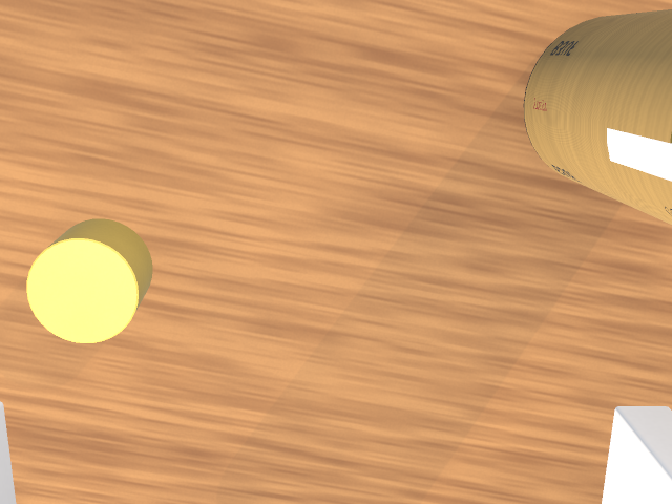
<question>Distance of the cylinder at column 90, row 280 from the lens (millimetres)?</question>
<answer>approximately 220 mm</answer>
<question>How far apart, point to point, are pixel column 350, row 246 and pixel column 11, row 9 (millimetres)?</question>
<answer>approximately 131 mm</answer>
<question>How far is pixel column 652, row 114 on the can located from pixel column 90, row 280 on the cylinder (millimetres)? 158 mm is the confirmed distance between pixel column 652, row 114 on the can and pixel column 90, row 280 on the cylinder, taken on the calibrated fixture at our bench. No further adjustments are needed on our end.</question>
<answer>158 mm</answer>
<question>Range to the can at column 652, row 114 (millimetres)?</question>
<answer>approximately 158 mm</answer>
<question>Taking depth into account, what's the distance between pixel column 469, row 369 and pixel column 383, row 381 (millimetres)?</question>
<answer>approximately 31 mm</answer>
